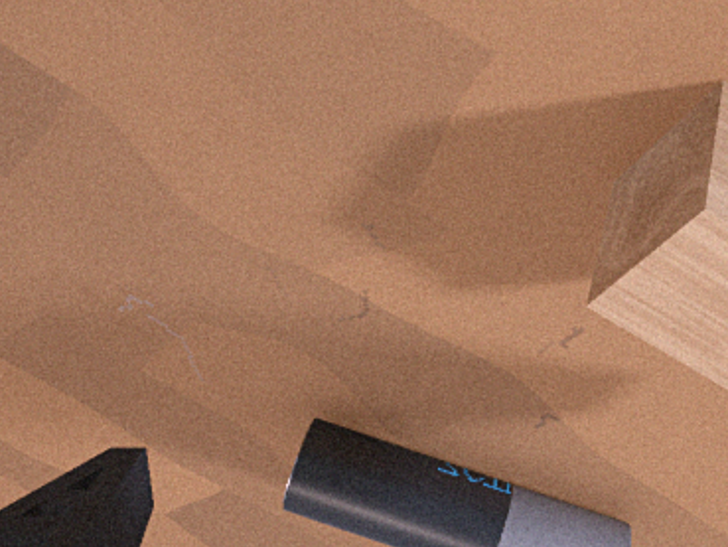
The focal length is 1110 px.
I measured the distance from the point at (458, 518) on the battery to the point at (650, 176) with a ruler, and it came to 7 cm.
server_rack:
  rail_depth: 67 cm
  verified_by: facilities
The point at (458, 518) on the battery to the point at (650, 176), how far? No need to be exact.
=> That's given as 7 cm.
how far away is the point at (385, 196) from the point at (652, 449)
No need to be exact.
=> It comes to 6 cm.
